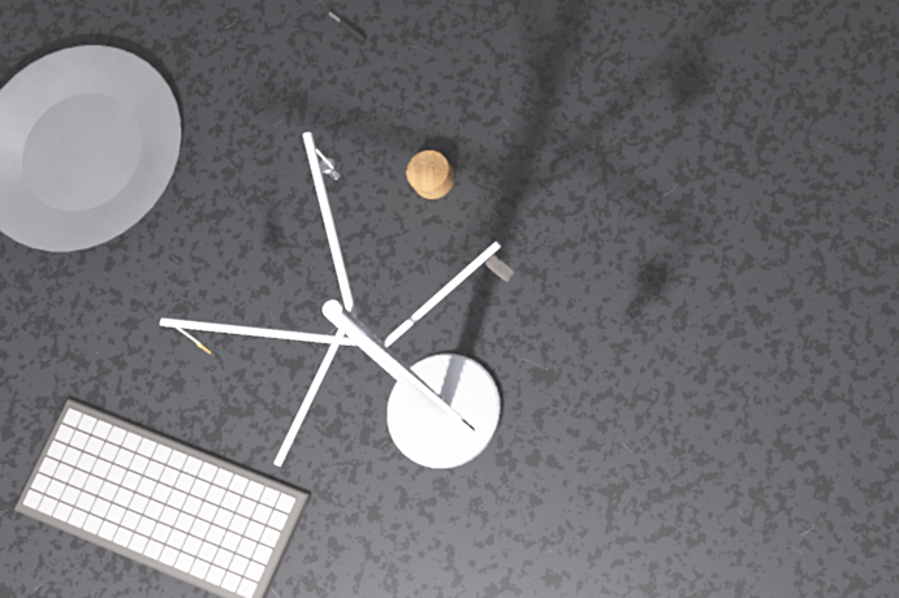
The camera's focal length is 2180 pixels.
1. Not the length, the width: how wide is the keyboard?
It measures about 0.13 m.
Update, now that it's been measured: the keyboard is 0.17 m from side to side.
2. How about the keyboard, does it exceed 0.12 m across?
yes
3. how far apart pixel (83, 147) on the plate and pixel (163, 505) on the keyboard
Straight line: 0.58 m.
